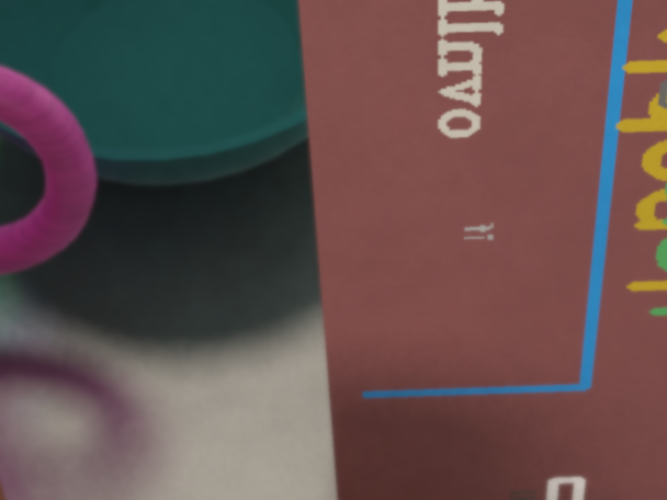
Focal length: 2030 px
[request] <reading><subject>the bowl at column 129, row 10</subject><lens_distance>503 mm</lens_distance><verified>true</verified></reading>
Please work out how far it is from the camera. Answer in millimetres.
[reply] Depth: 503 mm.
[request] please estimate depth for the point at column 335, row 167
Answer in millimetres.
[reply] It's 282 mm away.
